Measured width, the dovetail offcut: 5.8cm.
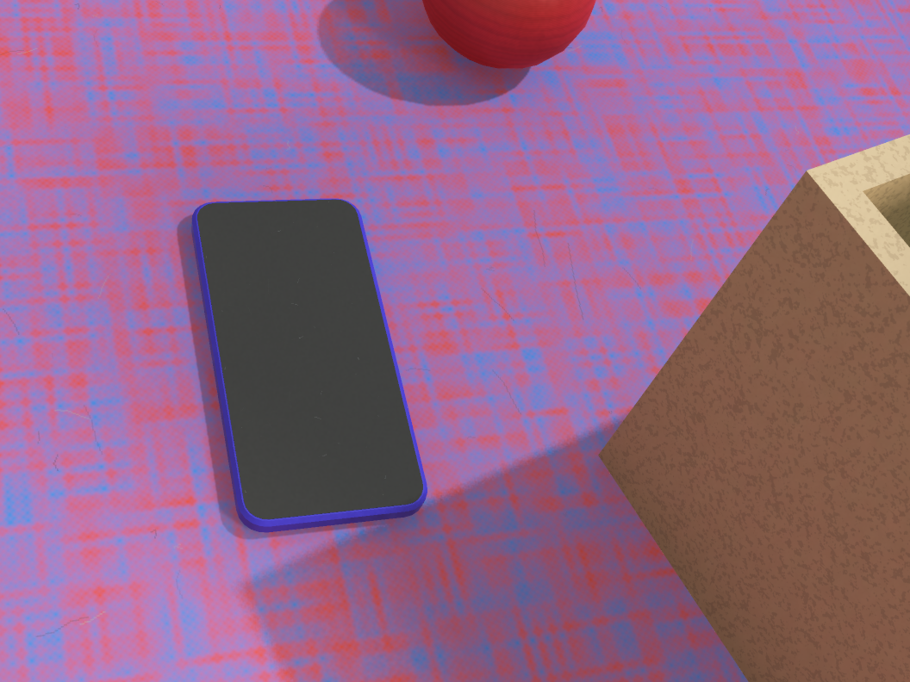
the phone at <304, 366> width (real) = 7cm
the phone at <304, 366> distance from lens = 46.5cm
